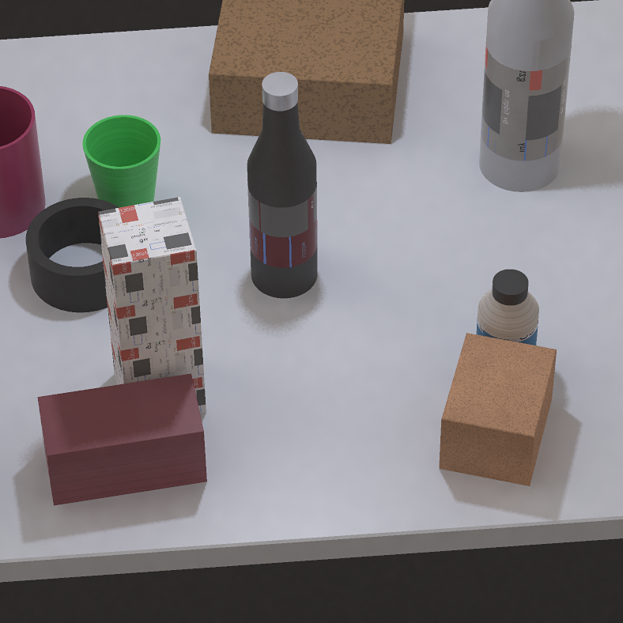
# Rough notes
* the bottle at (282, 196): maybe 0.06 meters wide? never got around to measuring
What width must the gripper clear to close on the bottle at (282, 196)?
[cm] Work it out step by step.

Distance from the camera ~ 213.2 cm
Edge pixels: (248, 185), (316, 184)
Apparent size = sqrt((316 - 248)**2 + (185 - 184)**2) = 68 px
Focal length ~ 2480 px
Actual size = distance from the camera * apparent size / focal length = 213.2 * 68 / 2480 = 5.8 cm
